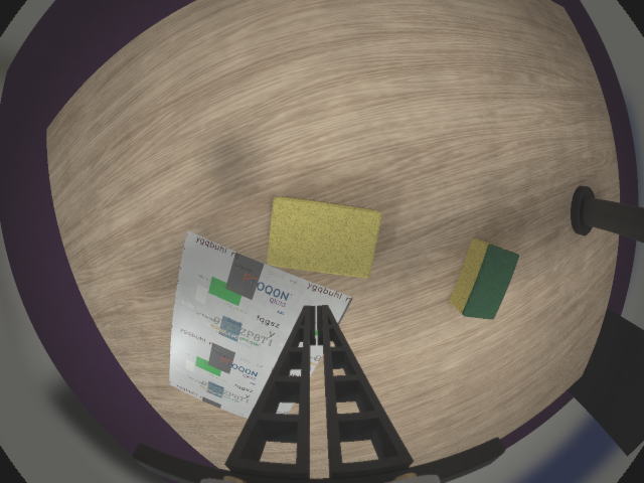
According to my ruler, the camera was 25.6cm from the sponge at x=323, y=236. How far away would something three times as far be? That comes to 76.8cm.
